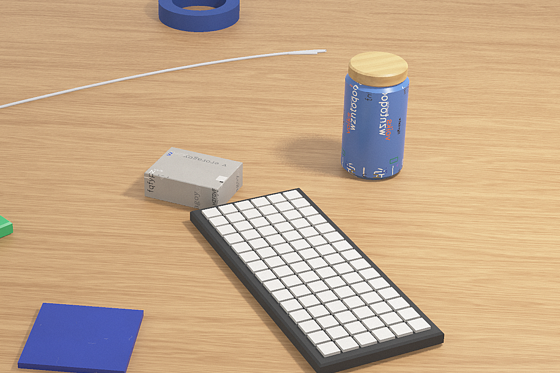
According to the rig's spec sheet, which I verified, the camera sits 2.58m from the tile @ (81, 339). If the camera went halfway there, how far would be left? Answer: Going by the figure you gave, it's 1.29m.
